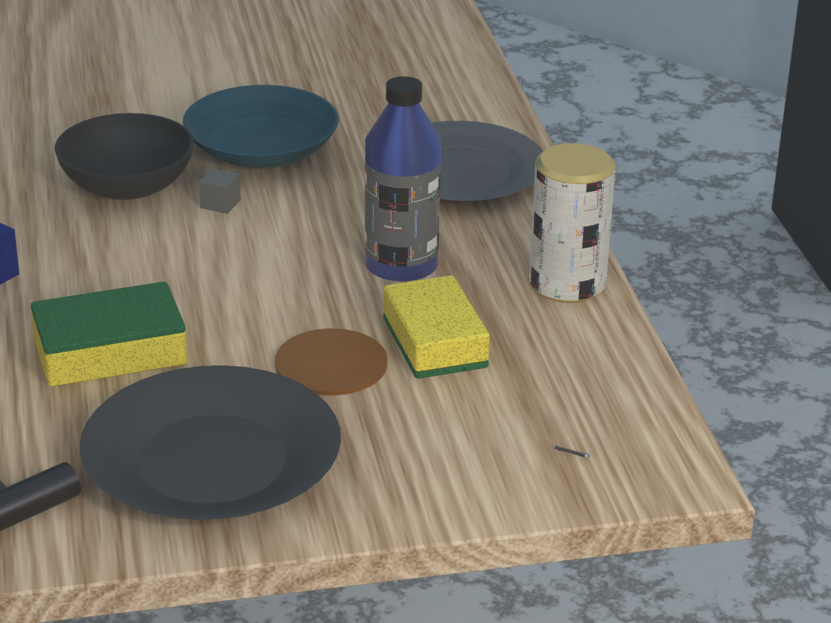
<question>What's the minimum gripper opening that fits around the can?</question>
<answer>0.06 m</answer>
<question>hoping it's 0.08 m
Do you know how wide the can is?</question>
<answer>0.06 m</answer>
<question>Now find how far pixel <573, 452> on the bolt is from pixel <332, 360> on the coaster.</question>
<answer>0.22 m</answer>
